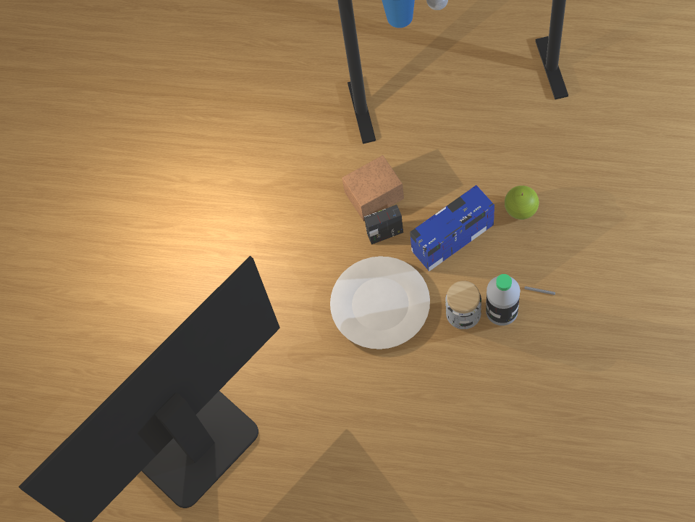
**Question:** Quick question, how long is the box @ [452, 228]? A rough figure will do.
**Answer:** 19 centimetres

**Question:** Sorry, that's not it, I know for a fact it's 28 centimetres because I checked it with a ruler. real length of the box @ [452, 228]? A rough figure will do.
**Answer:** 28 centimetres

